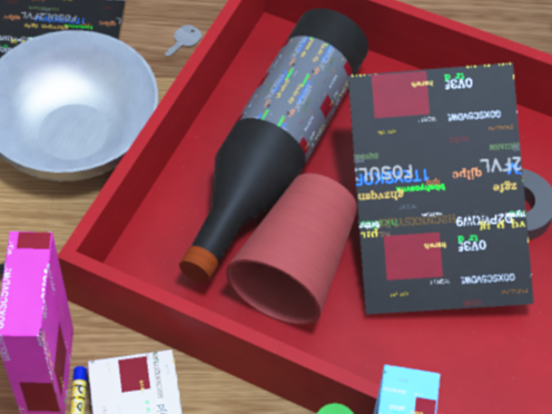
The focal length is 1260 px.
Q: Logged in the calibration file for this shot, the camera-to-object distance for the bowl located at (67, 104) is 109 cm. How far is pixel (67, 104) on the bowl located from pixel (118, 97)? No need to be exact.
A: about 5 cm
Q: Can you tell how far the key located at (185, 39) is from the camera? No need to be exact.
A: about 114 cm
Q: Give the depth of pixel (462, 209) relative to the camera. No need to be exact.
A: about 98 cm
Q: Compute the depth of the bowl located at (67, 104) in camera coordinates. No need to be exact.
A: 109 cm
